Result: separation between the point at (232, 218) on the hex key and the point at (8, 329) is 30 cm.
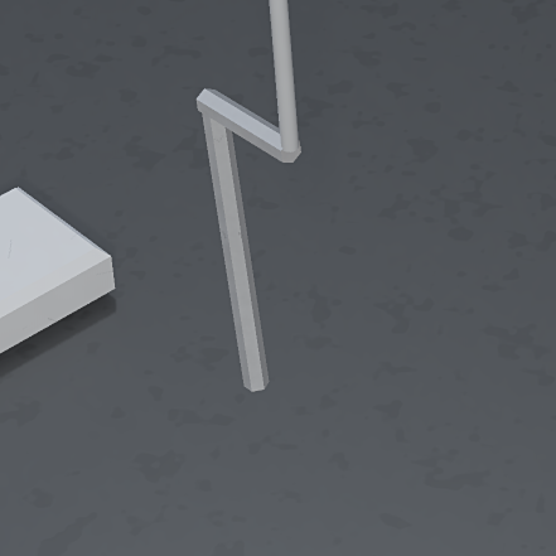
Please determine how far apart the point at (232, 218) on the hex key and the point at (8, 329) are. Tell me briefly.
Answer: 30 cm
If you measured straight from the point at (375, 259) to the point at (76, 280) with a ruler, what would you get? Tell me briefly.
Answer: Straight line: 8.1 cm.
